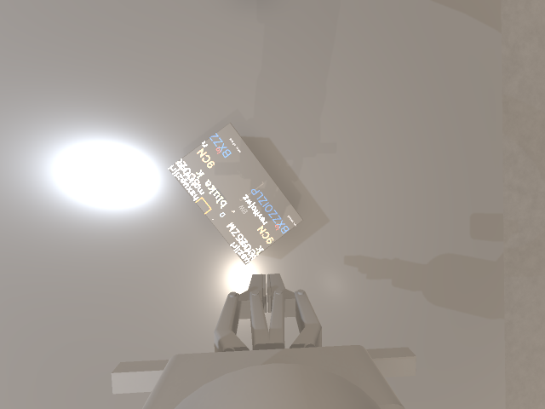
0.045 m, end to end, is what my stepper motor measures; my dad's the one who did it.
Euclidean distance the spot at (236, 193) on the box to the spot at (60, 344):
0.353 m.
